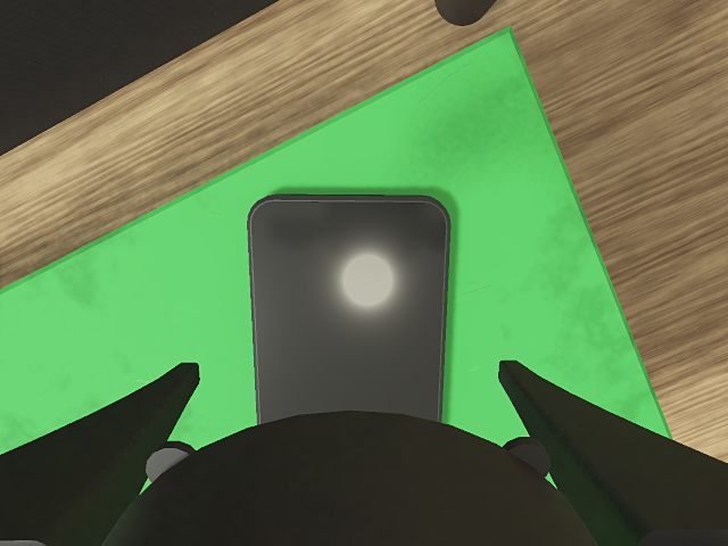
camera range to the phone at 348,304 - 19.1 centimeters
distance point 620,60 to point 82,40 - 76.6 centimeters
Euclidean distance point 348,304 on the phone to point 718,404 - 102.3 centimeters
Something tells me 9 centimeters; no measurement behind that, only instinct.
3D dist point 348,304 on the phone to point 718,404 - 102.3 centimeters
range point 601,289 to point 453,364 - 6.3 centimeters
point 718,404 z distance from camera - 94 centimeters
